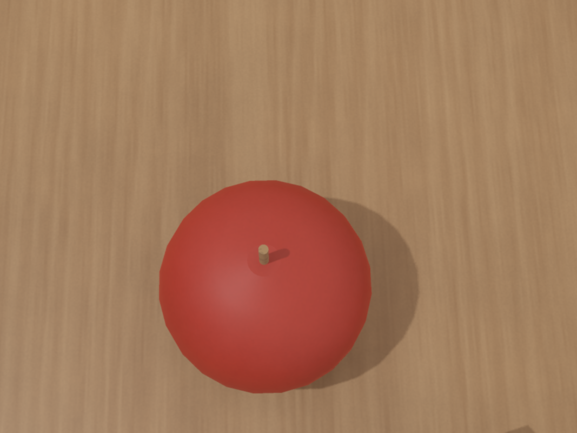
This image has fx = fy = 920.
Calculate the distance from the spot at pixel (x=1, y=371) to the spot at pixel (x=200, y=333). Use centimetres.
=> 8 cm
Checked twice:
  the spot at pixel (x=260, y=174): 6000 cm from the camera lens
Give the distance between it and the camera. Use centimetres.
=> It looks closer to 30.6 cm, so I'd double-check that 6000 cm.
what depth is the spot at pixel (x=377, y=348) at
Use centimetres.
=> 28.9 cm
